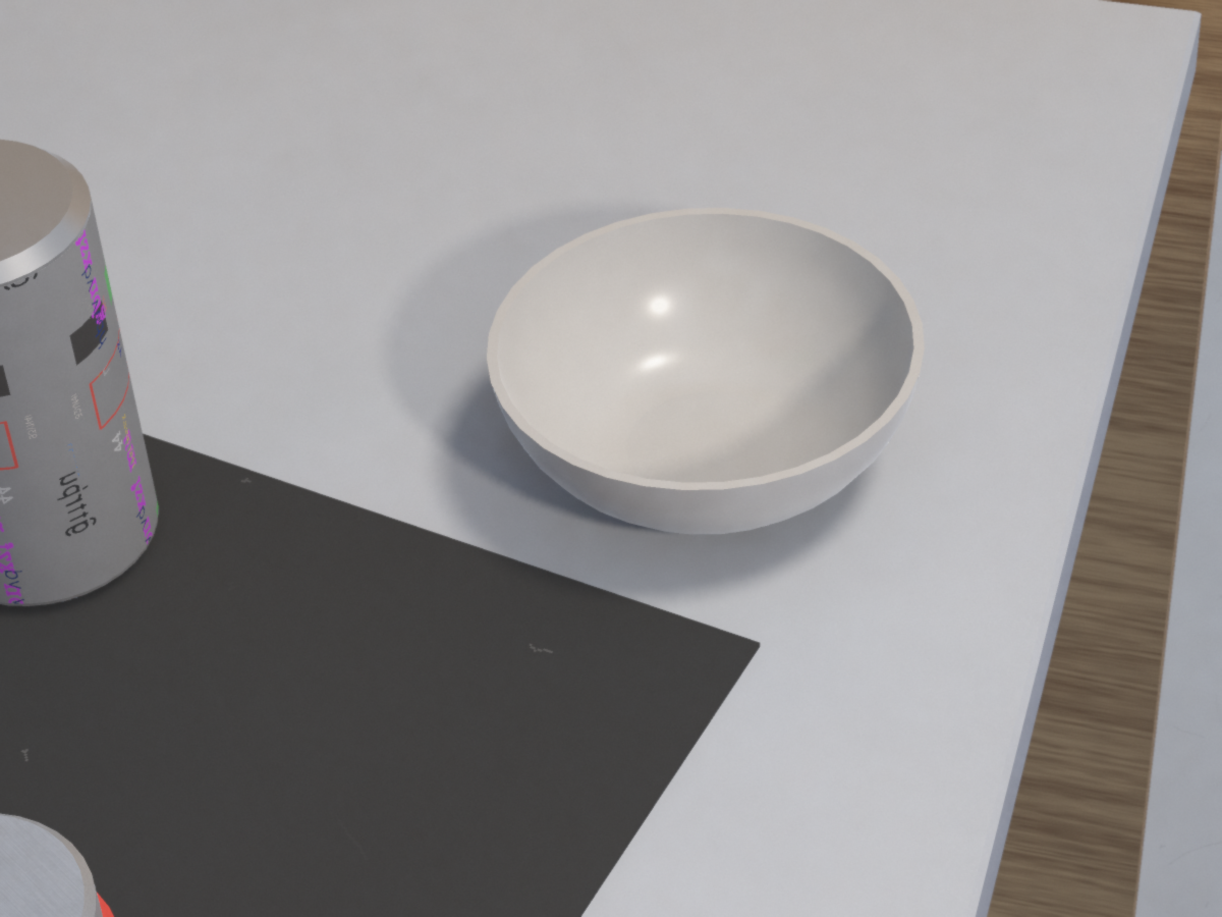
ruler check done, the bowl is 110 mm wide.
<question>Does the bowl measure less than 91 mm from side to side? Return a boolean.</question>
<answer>false</answer>
